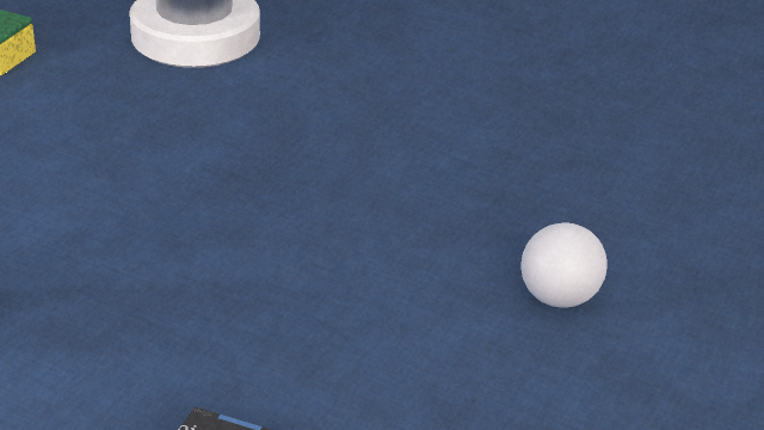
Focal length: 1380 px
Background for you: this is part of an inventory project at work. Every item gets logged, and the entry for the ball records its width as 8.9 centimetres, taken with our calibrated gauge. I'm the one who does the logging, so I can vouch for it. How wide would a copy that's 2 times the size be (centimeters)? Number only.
17.8

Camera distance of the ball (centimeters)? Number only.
145.2

